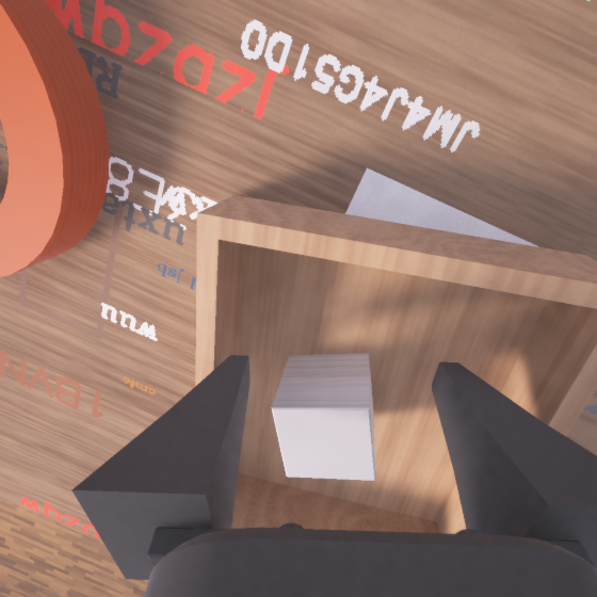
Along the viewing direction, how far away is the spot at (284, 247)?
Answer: About 10.7 centimeters.
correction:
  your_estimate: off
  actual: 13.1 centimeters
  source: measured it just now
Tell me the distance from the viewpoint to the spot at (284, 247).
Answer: 13.1 centimeters.
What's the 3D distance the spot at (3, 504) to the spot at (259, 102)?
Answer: About 290.8 centimeters.
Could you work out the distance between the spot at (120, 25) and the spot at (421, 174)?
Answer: About 13.9 centimeters.
